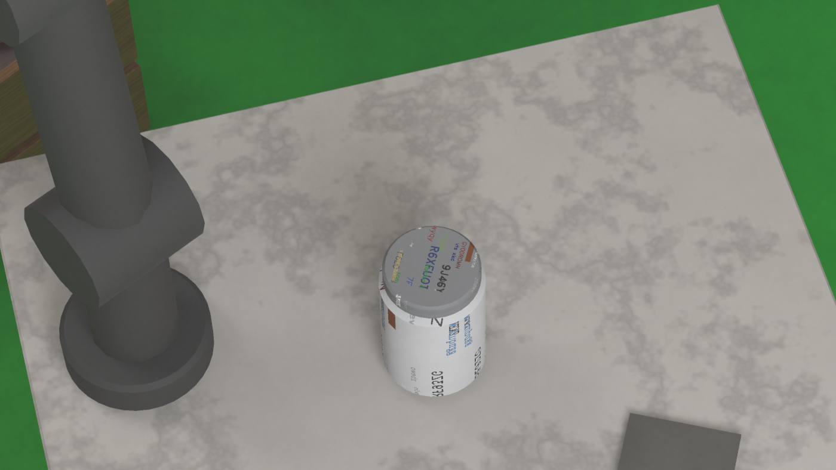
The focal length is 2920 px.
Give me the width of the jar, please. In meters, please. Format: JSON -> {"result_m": 0.08}
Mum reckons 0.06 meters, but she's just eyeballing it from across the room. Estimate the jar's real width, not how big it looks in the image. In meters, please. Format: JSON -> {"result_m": 0.08}
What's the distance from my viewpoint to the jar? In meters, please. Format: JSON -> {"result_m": 2.06}
